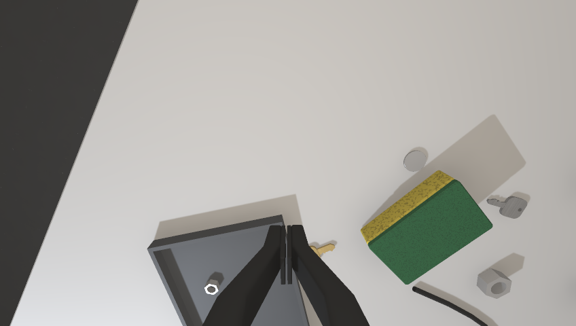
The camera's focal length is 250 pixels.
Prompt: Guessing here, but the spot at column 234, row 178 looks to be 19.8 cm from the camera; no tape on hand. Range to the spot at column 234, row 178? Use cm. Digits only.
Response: 23.5

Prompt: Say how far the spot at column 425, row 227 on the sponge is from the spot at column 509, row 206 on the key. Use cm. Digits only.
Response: 10.2

